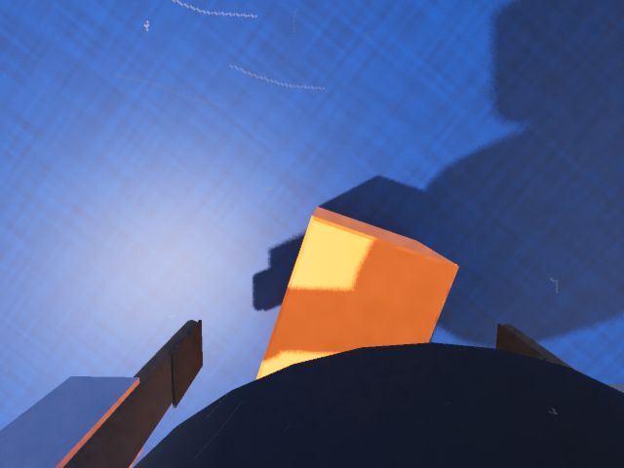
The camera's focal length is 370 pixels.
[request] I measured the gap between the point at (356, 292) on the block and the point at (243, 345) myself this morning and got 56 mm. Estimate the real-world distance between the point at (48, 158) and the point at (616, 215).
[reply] About 166 mm.
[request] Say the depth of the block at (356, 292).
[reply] About 74 mm.
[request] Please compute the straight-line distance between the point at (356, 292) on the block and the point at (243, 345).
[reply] 56 mm.
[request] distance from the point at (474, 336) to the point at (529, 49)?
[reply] About 82 mm.
